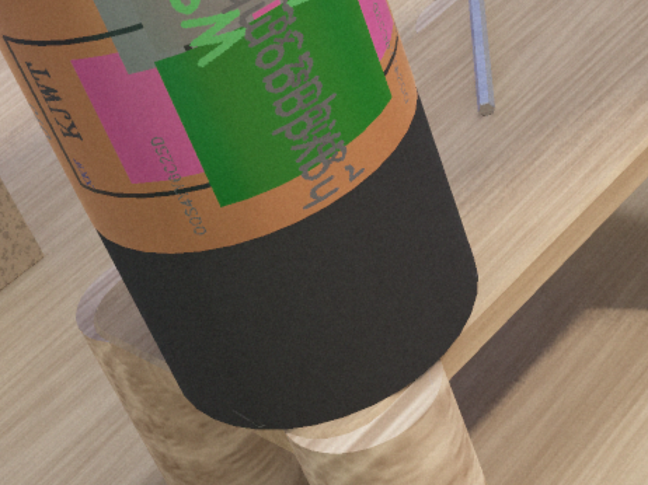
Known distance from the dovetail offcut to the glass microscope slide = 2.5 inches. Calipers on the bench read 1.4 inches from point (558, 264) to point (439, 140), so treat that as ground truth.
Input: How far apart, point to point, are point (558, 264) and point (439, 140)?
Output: 1.4 inches
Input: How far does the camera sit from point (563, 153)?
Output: Approximately 8.1 inches
